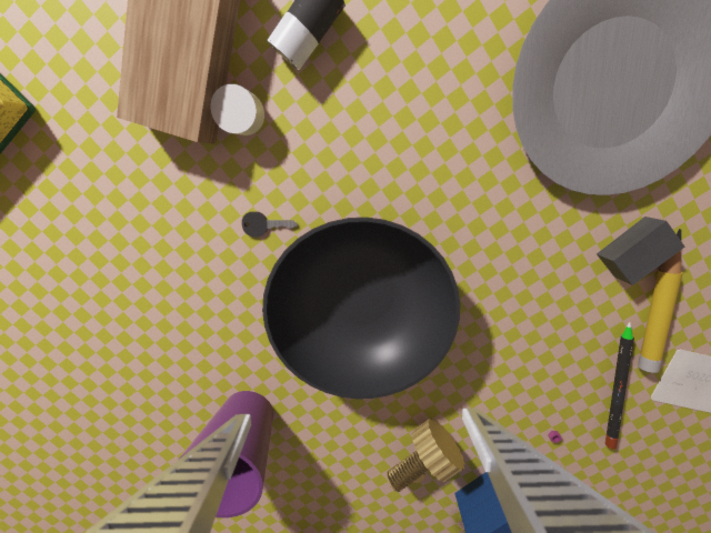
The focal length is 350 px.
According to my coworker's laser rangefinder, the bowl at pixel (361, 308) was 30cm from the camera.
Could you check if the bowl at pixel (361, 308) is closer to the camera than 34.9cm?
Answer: yes
